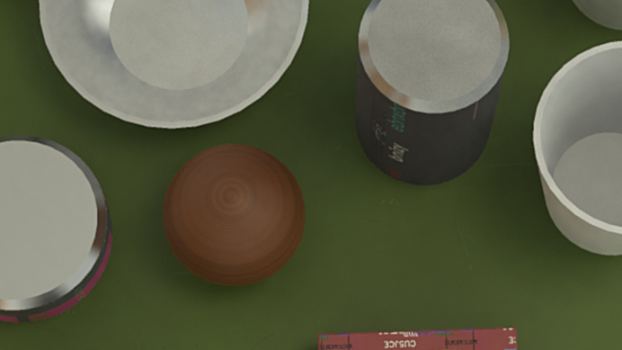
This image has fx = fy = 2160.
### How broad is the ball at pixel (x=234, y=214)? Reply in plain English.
For the ball at pixel (x=234, y=214), the width is 2.6 inches.

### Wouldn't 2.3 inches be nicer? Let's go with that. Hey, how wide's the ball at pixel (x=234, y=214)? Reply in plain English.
The true width of the ball at pixel (x=234, y=214) is 2.6 inches.

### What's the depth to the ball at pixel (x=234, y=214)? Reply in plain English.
Measured from the camera, the ball at pixel (x=234, y=214) is 38.5 inches away.

